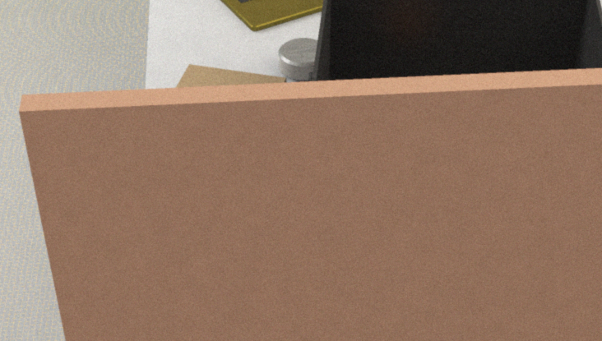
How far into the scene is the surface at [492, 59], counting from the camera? 173.3 centimetres, roughly.
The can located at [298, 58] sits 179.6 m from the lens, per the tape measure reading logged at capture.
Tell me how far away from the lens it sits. That 179.6 m doesn't fit this picture. I'd estimate 179.6 centimetres.
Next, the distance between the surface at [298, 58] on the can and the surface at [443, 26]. ~24.9 centimetres
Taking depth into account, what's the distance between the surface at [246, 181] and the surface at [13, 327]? Just about 151.7 centimetres.
